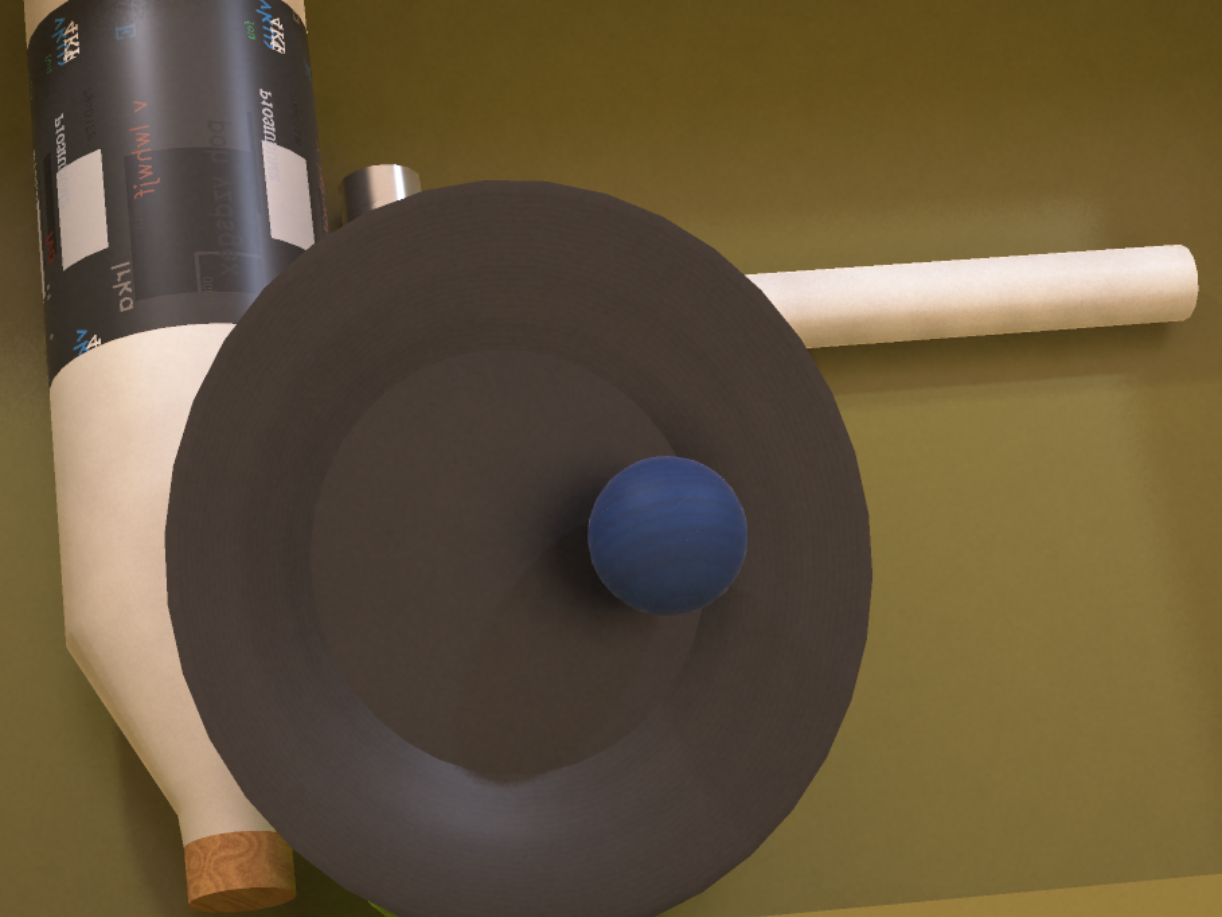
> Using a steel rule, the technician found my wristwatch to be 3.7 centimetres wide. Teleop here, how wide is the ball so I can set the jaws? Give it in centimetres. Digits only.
4.2
